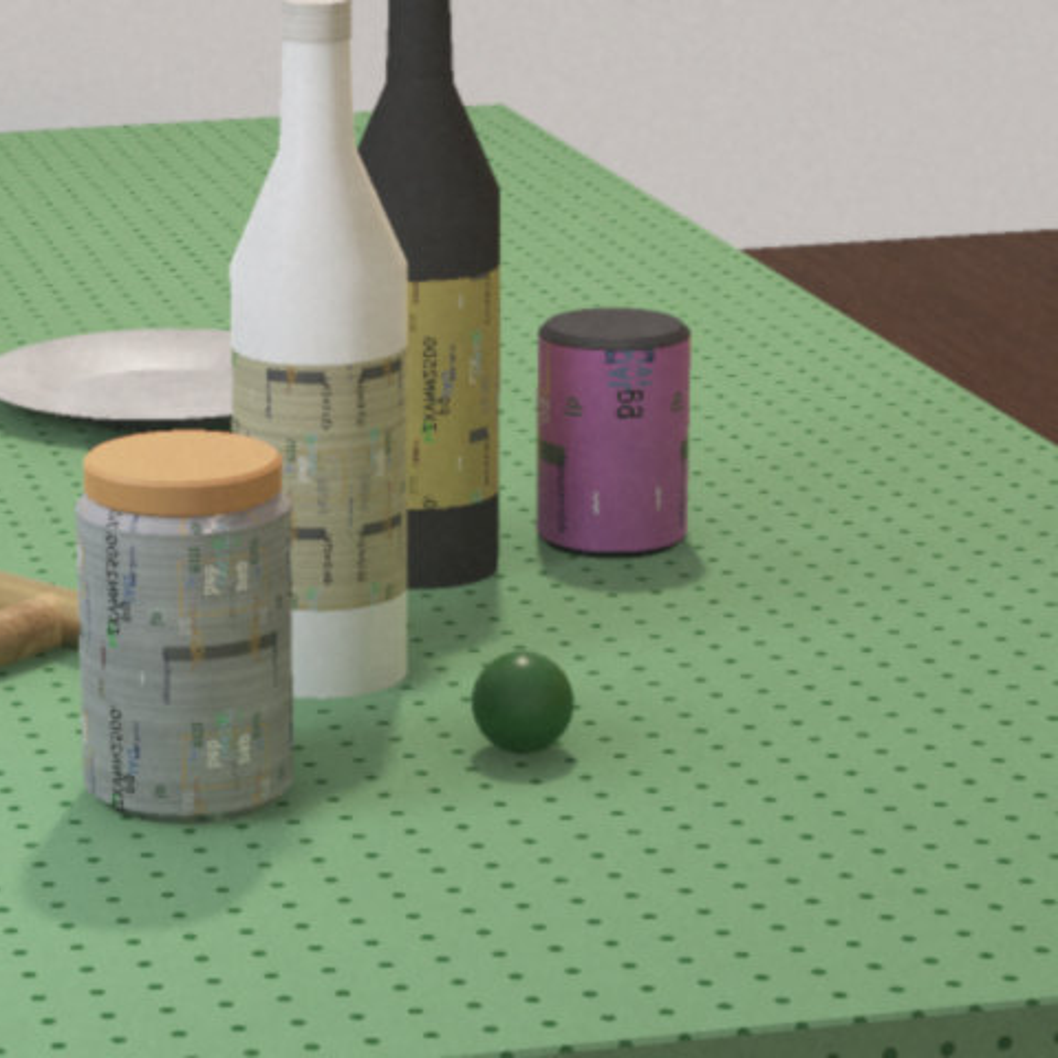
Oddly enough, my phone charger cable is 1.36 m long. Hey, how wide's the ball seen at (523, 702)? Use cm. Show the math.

Depth ≈ 158.7 cm
Edges: (472, 702), (571, 702)
Span in the image = 571 - 472 = 99 px
Focal length ≈ 3830 px
True span = depth · span in the image / focal length = 158.7 · 99 / 3830 = 4.1 cm
